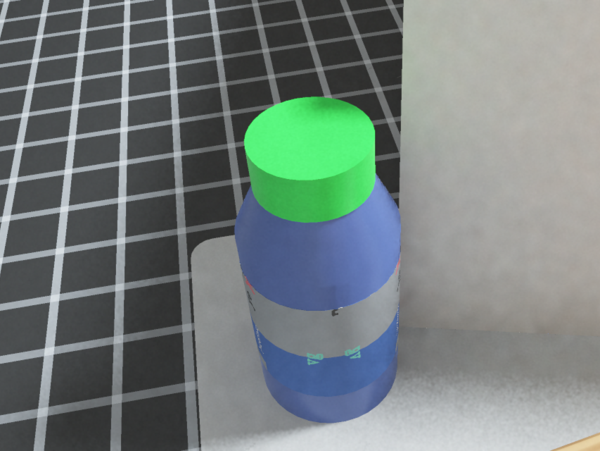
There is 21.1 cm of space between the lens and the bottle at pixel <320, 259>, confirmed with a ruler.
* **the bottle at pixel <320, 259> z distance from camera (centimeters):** 21.1
